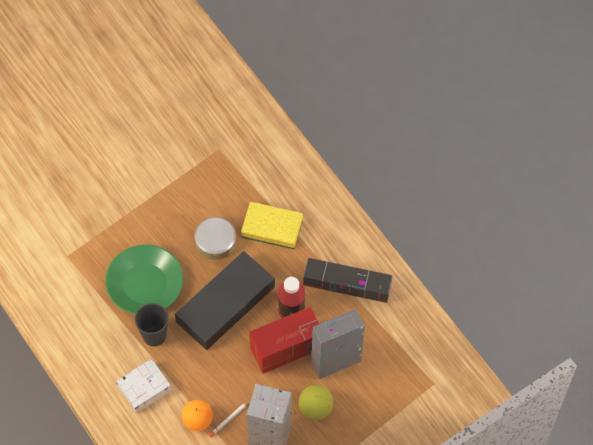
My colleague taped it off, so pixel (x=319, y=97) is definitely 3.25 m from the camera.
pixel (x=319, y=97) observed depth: 3.25 m
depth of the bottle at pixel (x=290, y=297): 2.49 m
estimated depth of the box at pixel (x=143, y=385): 2.48 m
